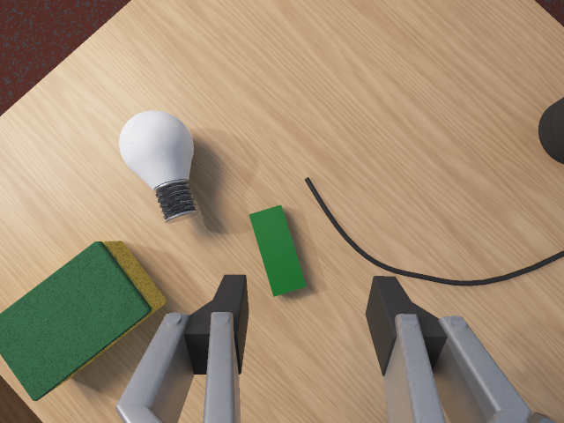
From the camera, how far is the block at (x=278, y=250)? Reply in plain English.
The camera depth at the block at (x=278, y=250) is 9.5 inches.
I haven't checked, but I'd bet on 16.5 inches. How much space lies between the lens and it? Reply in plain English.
The block at (x=278, y=250) has a depth from the camera of 9.5 inches.
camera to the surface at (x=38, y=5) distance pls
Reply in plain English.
The camera is separated from the surface at (x=38, y=5) by 49.2 inches.
